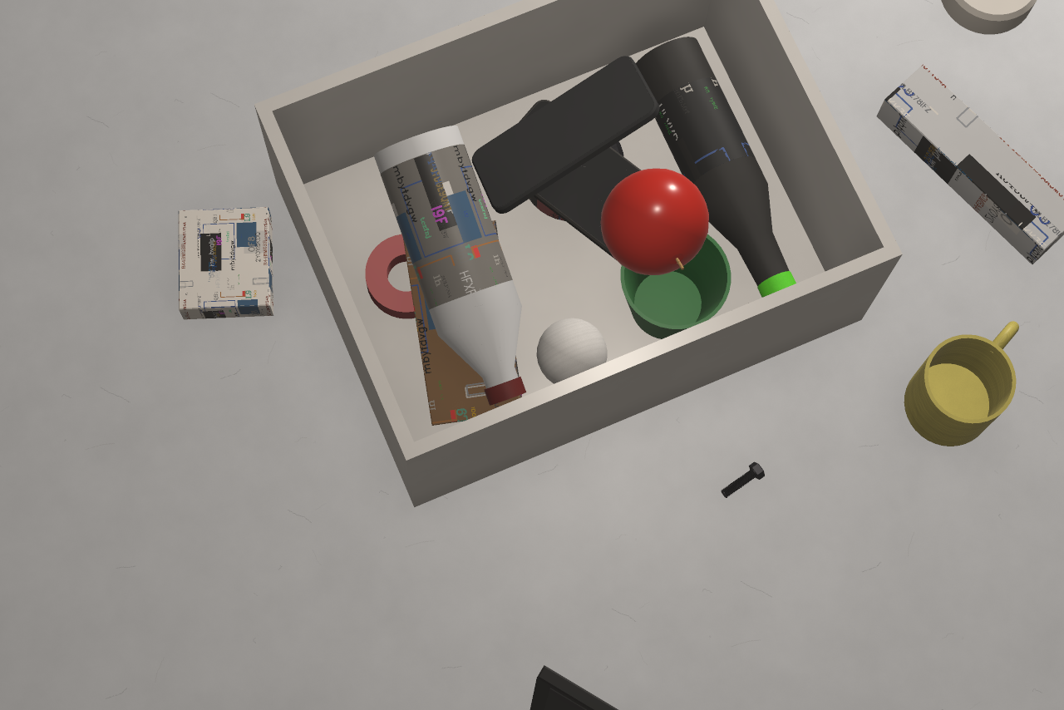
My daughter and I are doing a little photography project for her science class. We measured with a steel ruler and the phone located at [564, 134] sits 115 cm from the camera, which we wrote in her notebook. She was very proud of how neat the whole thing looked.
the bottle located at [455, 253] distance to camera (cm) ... 111
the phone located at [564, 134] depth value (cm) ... 115
